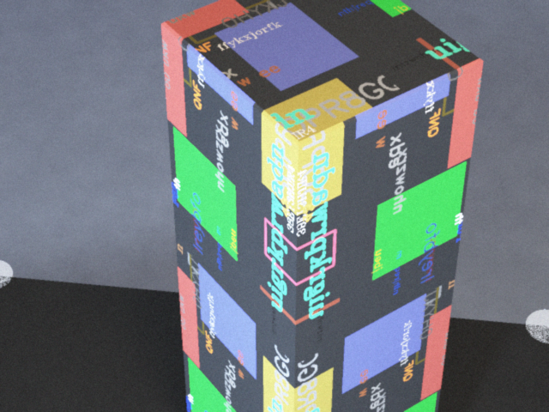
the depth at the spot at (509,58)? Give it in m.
2.539 meters
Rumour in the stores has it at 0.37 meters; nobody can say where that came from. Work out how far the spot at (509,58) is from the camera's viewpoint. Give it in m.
2.539 meters
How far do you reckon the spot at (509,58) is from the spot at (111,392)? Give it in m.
2.071 meters
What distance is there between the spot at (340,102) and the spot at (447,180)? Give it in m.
0.057 meters
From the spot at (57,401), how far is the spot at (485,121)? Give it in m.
1.914 meters
